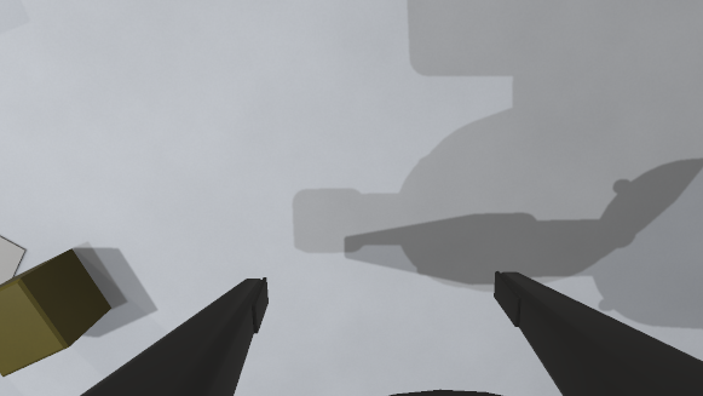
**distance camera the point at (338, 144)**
16.7 centimeters

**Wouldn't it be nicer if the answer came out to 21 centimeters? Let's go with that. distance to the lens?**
16.7 centimeters

